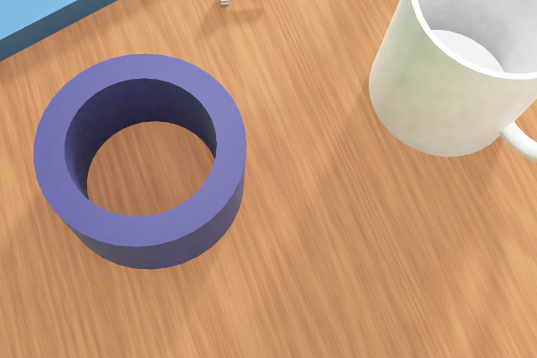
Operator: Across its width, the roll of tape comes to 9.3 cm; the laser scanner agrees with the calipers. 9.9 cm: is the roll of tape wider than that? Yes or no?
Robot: No
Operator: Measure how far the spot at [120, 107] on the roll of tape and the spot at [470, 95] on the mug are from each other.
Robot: 16.4 cm
